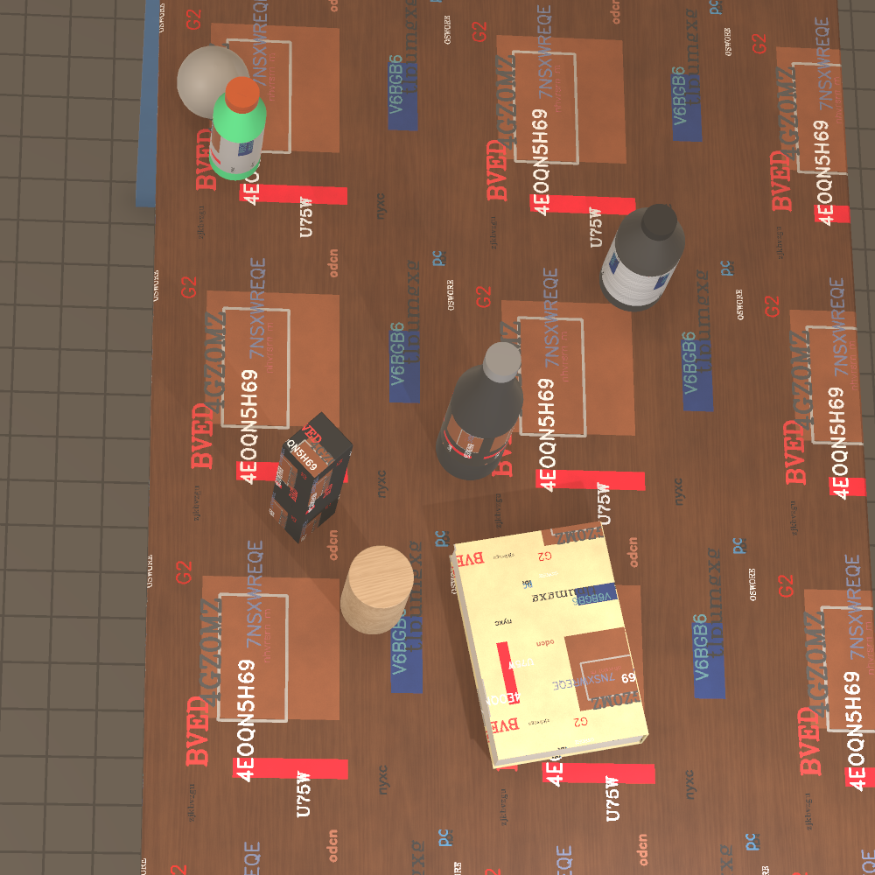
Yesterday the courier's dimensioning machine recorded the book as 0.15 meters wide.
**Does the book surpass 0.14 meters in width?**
yes

